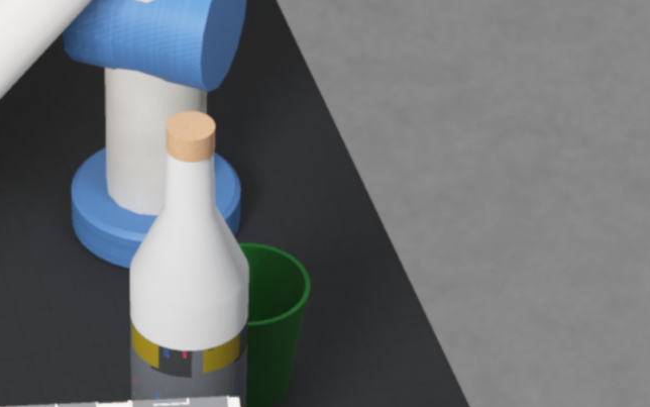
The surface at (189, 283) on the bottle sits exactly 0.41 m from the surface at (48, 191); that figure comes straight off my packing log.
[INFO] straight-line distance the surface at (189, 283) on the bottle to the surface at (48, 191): 0.41 m
